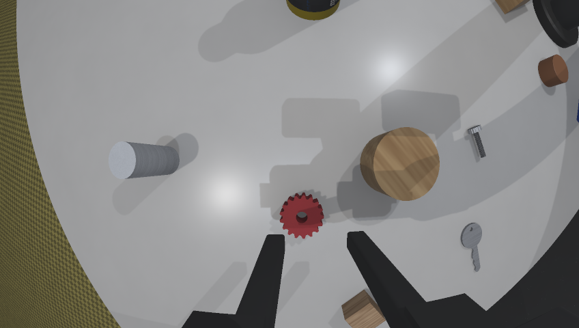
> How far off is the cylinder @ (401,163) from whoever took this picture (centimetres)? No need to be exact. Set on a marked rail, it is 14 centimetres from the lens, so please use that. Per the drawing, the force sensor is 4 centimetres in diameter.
14 centimetres
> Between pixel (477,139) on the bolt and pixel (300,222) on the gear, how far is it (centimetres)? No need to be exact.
14 centimetres
